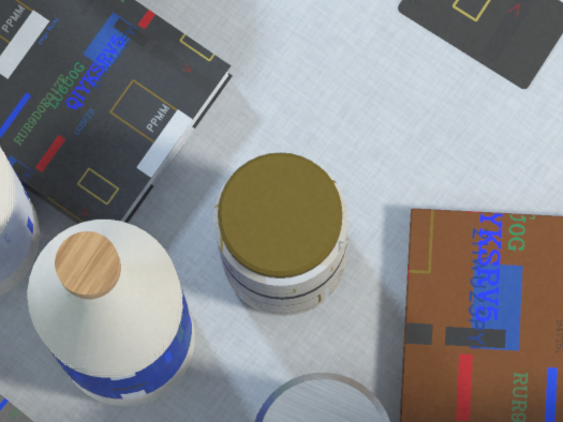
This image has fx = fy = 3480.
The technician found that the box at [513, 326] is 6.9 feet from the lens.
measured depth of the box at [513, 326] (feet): 6.9
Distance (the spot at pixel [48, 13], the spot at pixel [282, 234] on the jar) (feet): 0.8
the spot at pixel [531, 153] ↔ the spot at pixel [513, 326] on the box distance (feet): 0.4
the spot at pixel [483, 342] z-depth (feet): 6.9
